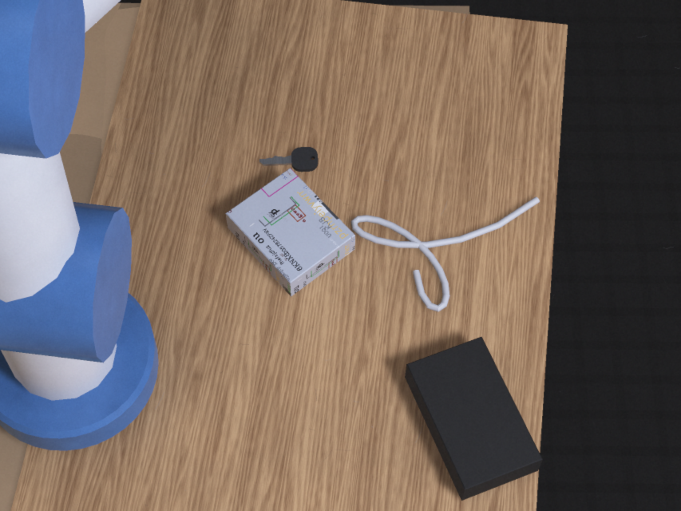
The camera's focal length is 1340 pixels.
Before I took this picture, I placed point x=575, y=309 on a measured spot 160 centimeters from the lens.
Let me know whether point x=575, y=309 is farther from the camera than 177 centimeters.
No
